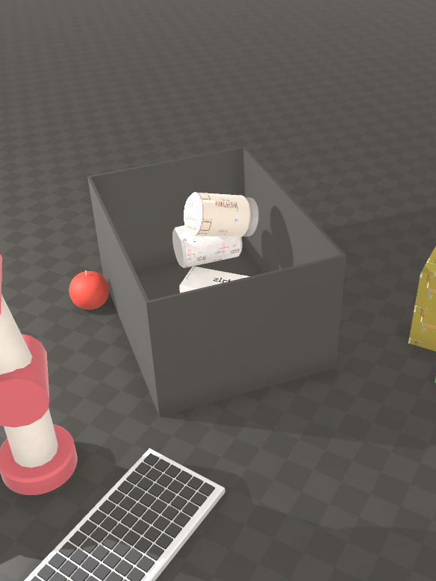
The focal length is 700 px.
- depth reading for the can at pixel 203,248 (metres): 1.227
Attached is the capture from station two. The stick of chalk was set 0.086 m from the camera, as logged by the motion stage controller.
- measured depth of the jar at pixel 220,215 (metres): 1.159
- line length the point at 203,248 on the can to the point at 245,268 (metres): 0.179
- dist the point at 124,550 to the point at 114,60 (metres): 1.919
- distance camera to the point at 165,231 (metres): 1.366
